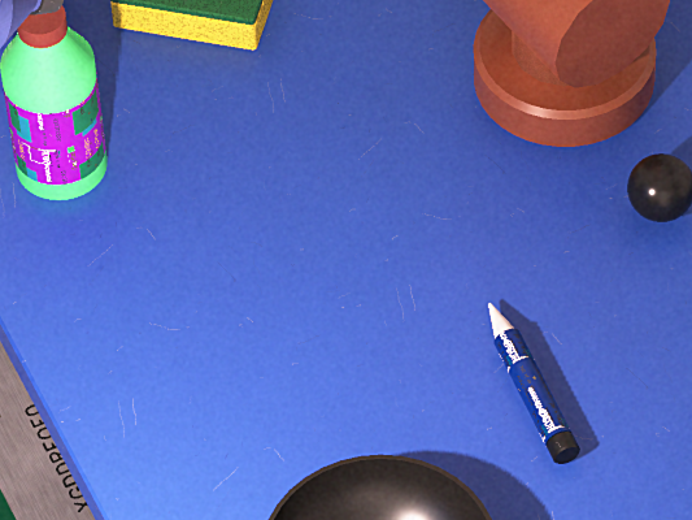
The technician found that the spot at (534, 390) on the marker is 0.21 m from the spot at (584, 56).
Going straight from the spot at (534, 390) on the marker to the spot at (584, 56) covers 0.21 m.
